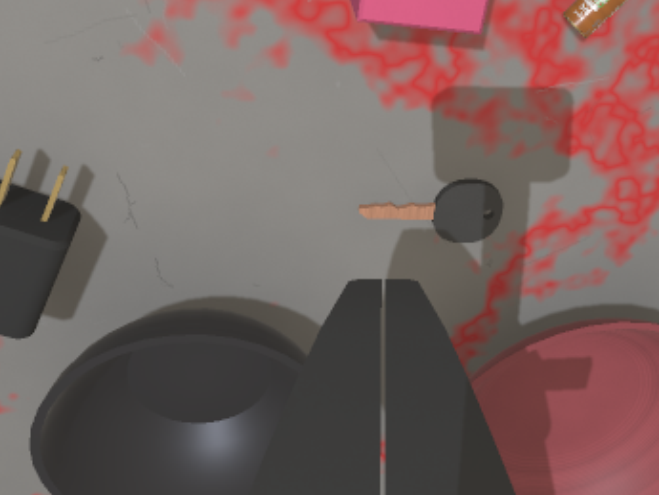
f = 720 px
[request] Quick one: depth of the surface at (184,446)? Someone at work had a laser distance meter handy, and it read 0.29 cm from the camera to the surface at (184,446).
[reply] 0.29 cm can't be right. It looks like about 0.287 m.
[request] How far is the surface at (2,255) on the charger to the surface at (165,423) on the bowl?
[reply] 0.1 m
